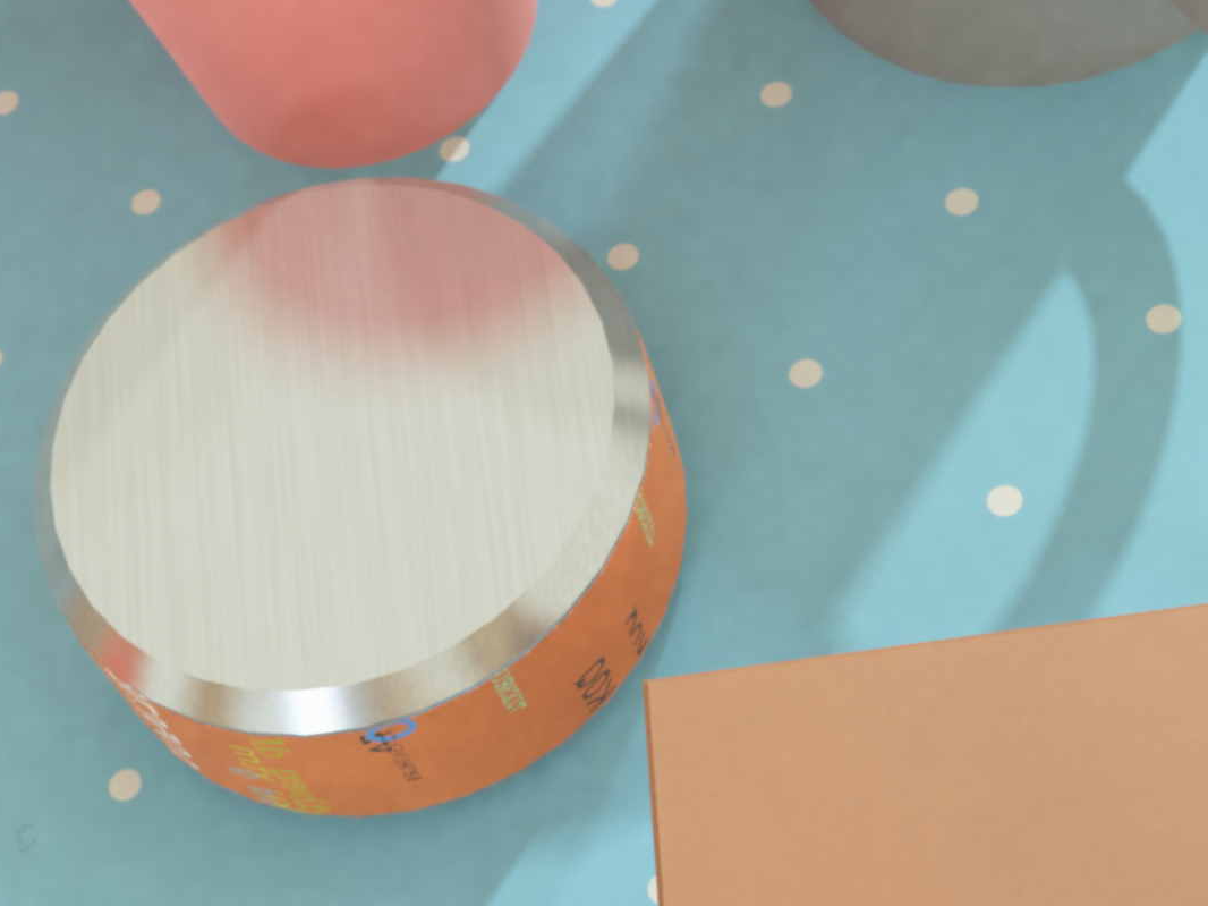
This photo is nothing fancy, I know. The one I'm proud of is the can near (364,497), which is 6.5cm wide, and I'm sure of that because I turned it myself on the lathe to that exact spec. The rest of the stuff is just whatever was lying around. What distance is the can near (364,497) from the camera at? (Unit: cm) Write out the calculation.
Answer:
Real span = 6.5 cm (from the question)
Edge pixels: (76, 634), (650, 366)
Span in the image = √((650 - 76)² + (634 - 366)²) = 633 px
Focal length ≈ 2890 px
Distance = focal length · real span / span in the image = 2890 · 6.5 / 633 = 29.7 cm
